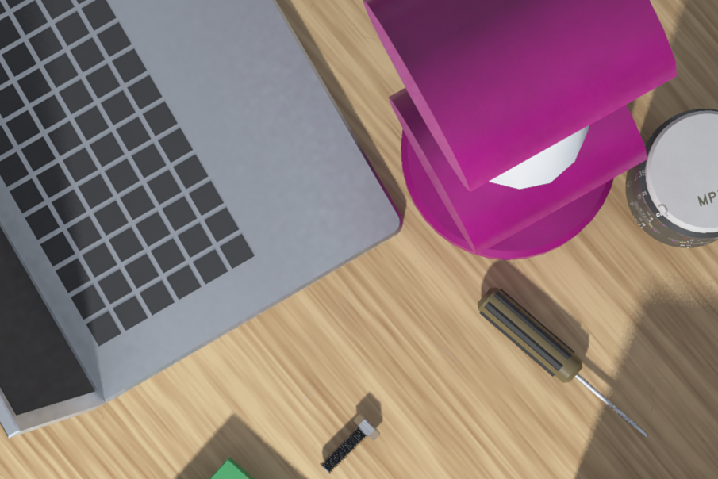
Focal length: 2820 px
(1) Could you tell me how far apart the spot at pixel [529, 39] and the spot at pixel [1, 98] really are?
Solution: about 1.9 feet
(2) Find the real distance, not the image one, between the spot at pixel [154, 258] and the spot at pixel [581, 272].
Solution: about 0.9 feet
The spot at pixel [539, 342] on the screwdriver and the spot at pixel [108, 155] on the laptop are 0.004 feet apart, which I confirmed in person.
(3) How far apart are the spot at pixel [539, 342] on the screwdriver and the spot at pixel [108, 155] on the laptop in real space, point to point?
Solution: About 1 foot, going by the photo. Is 0.004 feet a typo?
